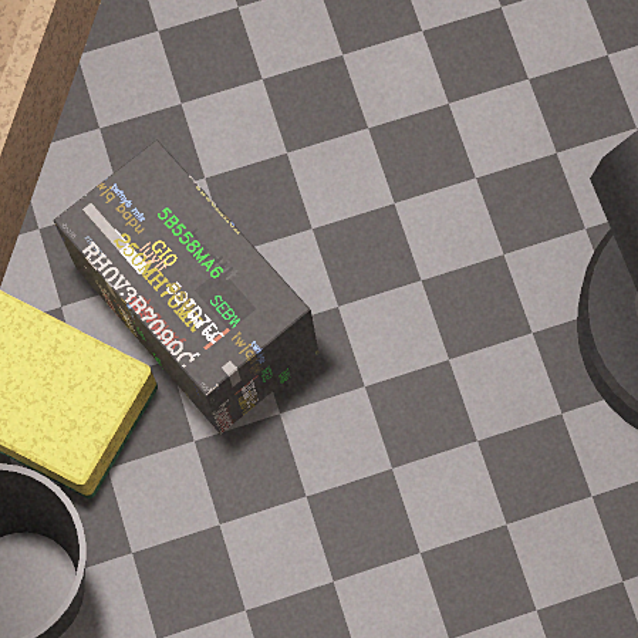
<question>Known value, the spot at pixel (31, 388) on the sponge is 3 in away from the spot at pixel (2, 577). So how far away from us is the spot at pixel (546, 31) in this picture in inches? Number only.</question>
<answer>36.8</answer>
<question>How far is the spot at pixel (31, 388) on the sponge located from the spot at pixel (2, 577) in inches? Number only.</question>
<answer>3</answer>
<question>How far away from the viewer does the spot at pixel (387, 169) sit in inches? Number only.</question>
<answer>36.2</answer>
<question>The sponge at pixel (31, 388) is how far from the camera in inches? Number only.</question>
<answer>34.2</answer>
